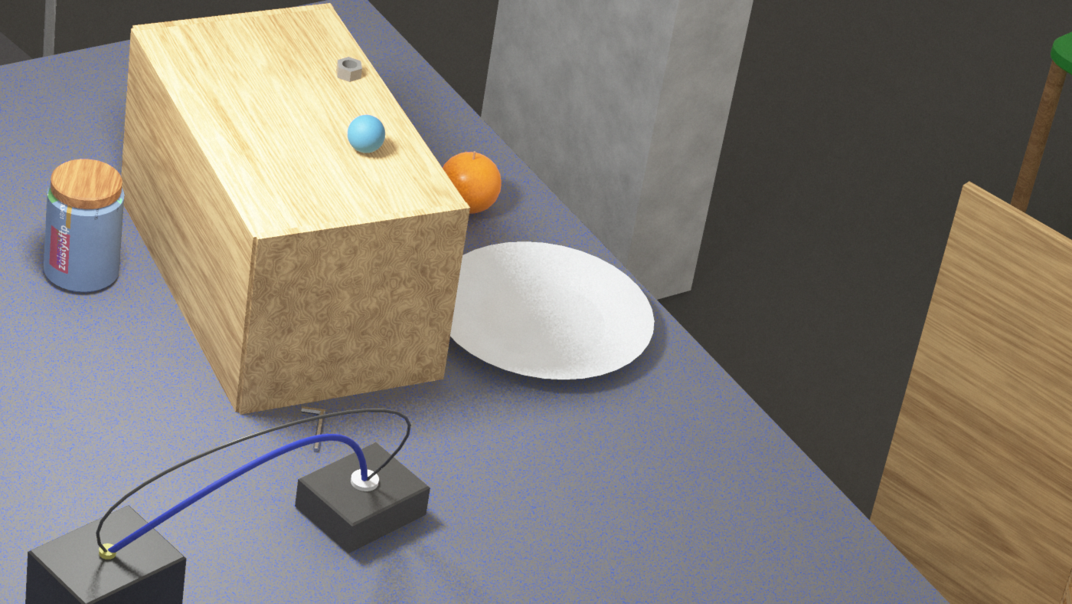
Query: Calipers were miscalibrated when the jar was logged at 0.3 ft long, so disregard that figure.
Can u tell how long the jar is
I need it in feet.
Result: ~0.5 ft
